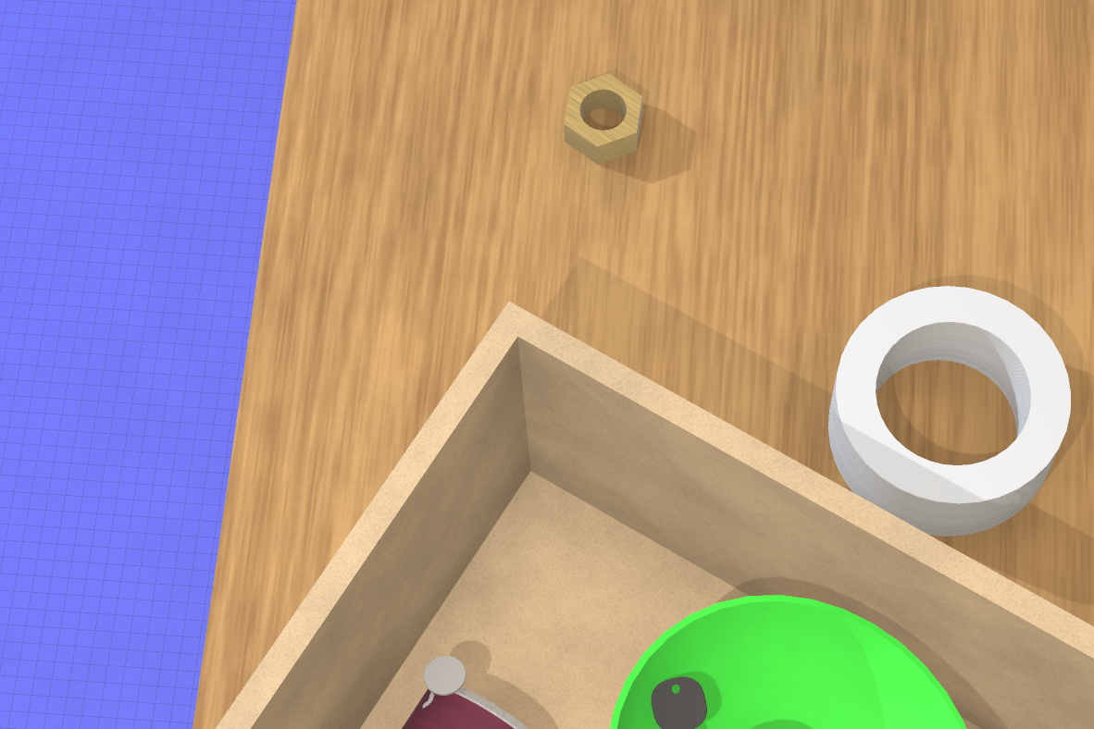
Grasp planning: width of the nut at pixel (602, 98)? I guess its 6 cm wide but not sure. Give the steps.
Distance ≈ 129.1 cm
Endpoints: (565, 113), (639, 124)
Span in the image = √((639 - 565)² + (124 - 113)²) = 75 px
Focal length ≈ 2460 px
Real span = distance × span in the image / focal length = 129.1 × 75 / 2460 = 3.9 cm
